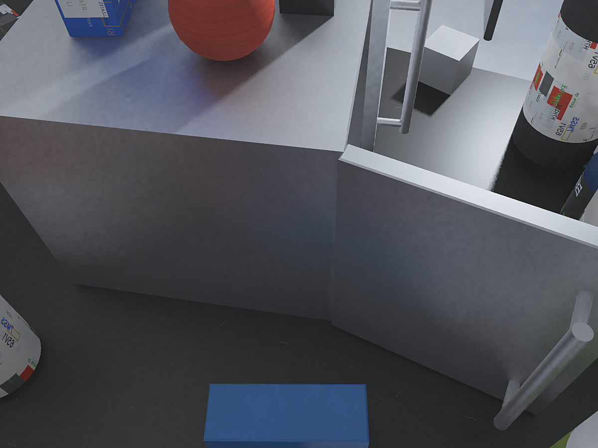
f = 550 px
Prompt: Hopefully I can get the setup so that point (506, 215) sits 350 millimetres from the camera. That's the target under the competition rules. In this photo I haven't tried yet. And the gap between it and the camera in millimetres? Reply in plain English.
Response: About 289 millimetres.

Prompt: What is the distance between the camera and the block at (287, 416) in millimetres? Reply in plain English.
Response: 388 millimetres, roughly.

